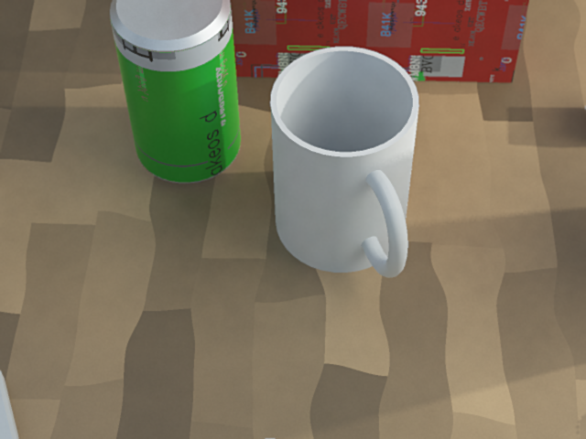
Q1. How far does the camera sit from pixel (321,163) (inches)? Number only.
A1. 22.7

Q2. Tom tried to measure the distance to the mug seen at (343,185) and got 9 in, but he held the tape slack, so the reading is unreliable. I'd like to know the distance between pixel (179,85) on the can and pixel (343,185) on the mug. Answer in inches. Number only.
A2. 4.3

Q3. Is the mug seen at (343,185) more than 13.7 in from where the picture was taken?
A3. yes

